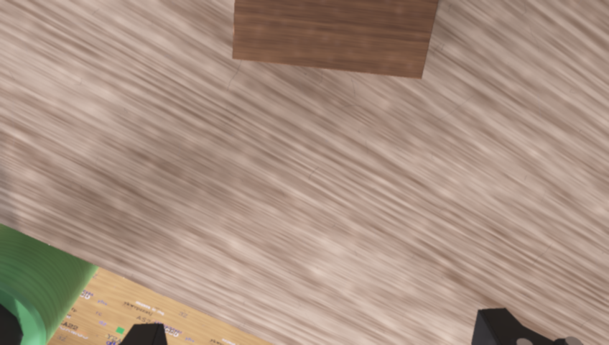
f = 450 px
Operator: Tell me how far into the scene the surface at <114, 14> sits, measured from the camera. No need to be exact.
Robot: about 10 in
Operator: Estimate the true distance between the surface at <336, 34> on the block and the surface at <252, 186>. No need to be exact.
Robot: about 4 in
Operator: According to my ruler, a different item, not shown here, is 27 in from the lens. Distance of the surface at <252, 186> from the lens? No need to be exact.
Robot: about 11 in
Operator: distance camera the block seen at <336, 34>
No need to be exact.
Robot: about 9 in
